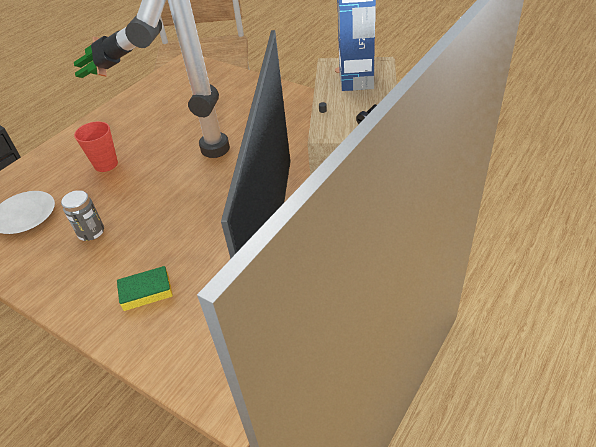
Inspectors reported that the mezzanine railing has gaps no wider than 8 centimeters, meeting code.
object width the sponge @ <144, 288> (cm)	7
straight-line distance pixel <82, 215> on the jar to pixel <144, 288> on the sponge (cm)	24
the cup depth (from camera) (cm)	136
